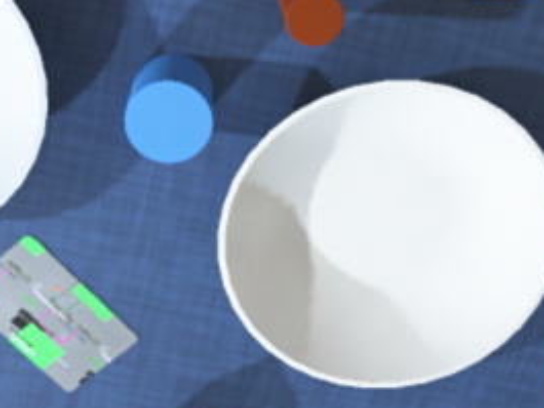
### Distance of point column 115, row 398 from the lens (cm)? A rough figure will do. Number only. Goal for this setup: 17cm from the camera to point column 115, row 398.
52

